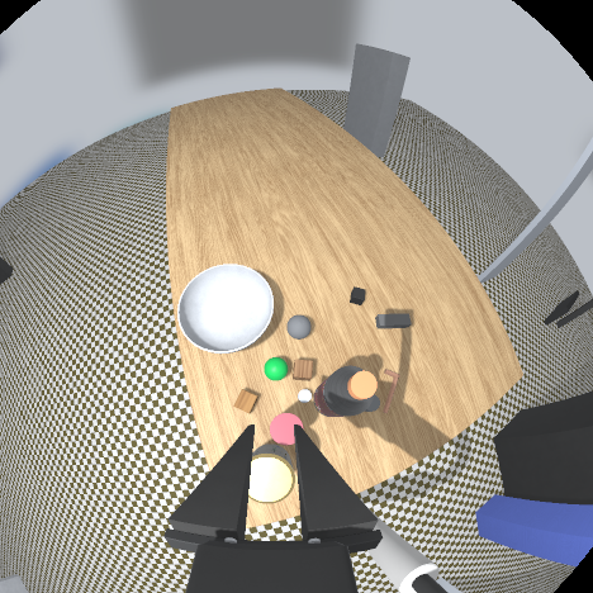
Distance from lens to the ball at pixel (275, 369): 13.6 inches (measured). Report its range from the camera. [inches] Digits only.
13.6
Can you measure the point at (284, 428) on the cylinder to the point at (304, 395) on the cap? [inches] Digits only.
3.5
